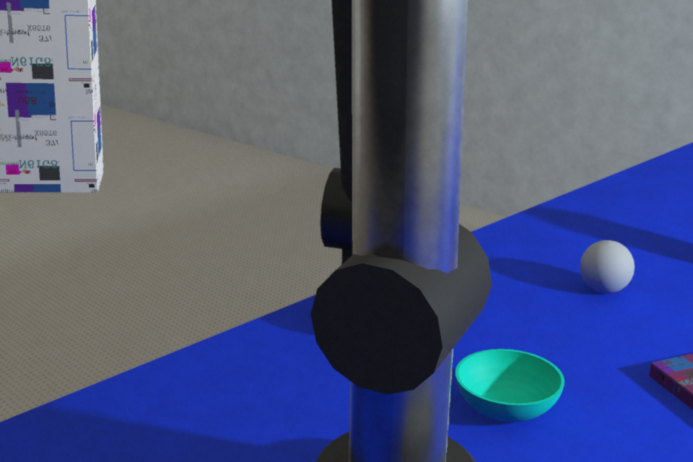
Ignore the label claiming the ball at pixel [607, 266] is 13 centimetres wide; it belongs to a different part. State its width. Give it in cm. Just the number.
6
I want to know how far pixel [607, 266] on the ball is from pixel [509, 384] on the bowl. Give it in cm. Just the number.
26
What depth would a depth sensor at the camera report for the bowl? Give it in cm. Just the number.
107
